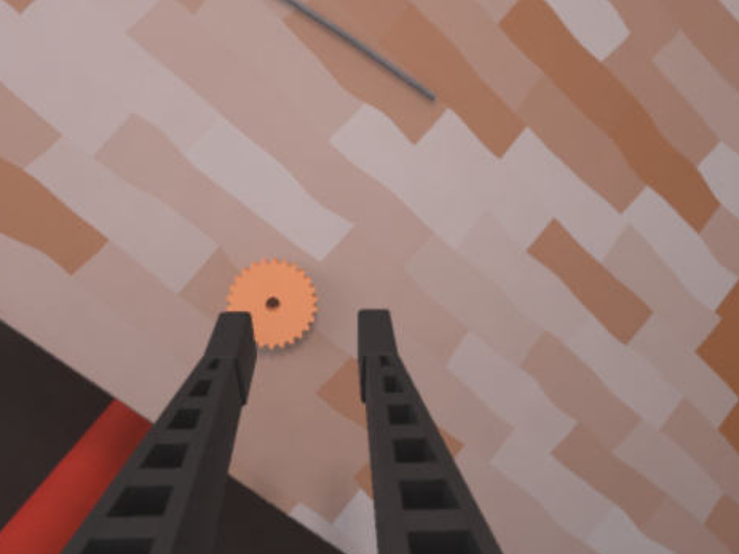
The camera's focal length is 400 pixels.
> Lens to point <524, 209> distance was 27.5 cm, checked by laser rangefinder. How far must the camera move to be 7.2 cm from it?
20.3 cm
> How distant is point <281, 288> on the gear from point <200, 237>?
5.7 cm
